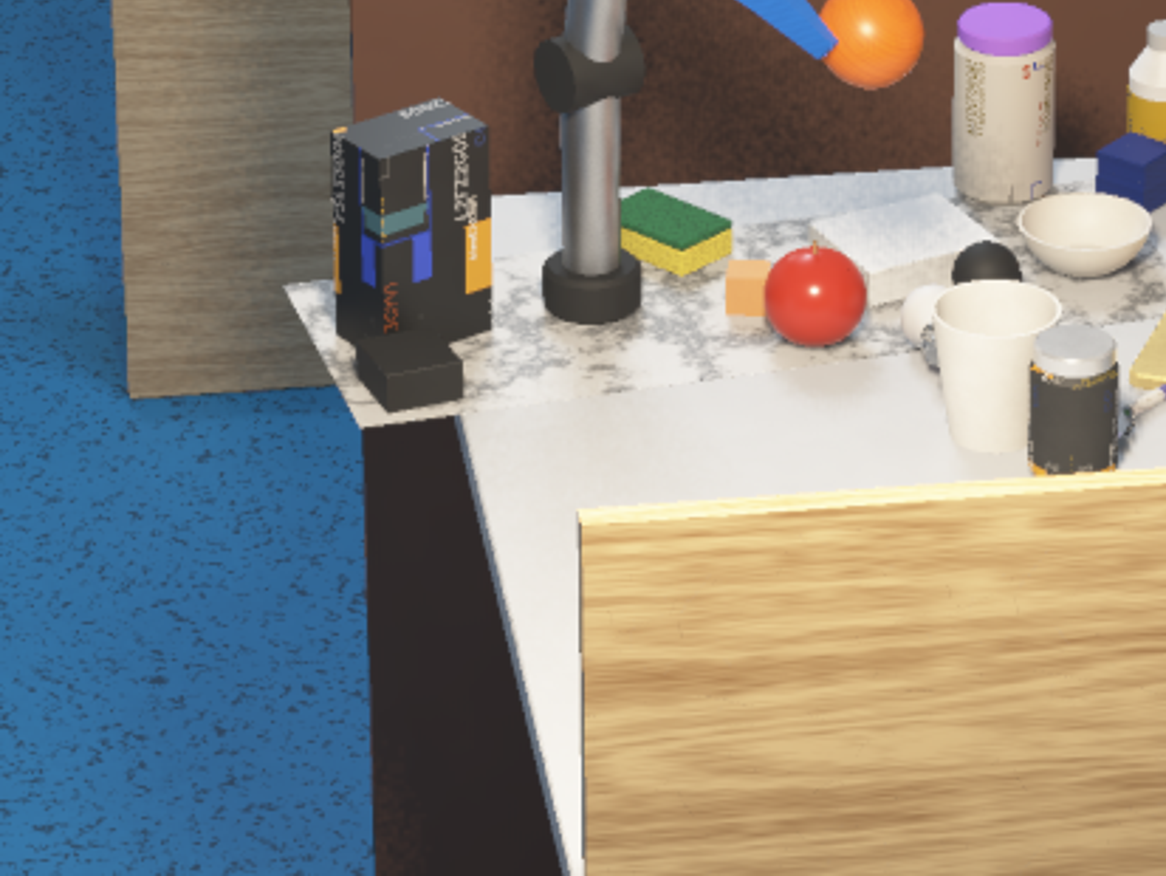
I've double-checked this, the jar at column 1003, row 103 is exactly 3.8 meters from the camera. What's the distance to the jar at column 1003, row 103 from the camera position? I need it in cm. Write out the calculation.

Depth = 380.0 cm (given)
There's nothing to calculate: the depth is 380.0 cm.
